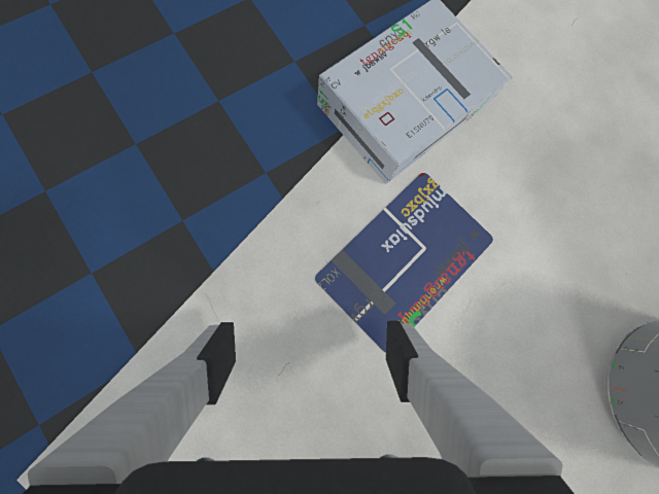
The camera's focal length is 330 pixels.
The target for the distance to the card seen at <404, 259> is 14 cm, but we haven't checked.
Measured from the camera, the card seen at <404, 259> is 17.6 cm away.
